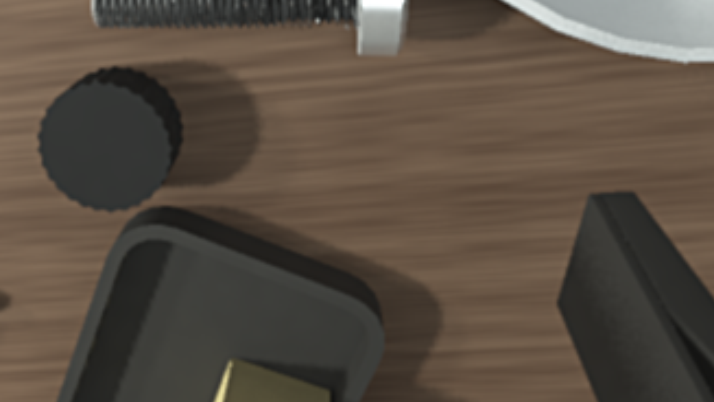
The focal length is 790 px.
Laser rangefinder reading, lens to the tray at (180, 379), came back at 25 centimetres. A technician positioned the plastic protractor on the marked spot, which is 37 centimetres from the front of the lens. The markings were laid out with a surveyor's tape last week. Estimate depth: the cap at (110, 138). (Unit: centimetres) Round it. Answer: About 20 centimetres
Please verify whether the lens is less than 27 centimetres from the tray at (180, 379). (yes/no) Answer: Yes
